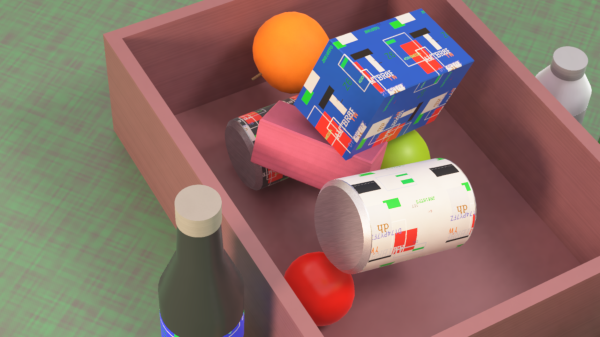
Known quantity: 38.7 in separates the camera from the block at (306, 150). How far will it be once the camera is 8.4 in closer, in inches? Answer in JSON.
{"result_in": 30.3}
